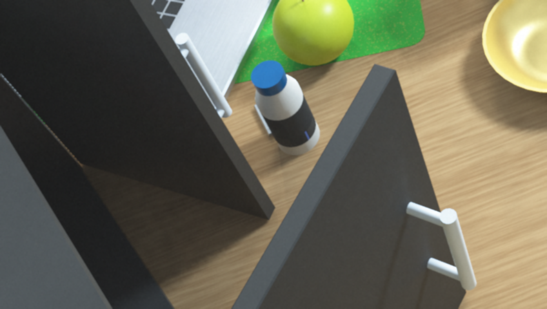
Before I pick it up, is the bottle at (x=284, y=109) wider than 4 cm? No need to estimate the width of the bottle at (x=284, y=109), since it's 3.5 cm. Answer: no
